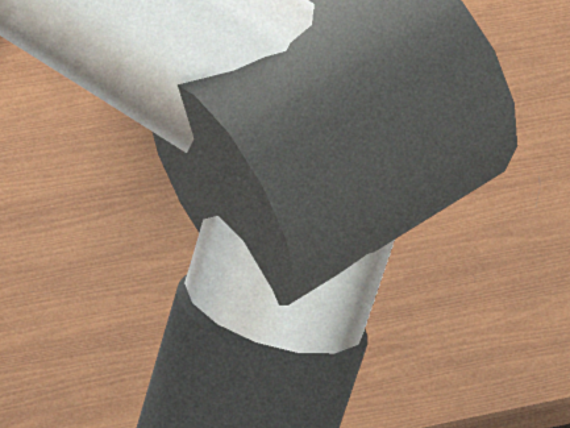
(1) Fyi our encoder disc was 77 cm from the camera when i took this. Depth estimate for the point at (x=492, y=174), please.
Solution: Approx. 59.1 cm
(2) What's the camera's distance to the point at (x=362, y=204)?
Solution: Approx. 54.8 cm
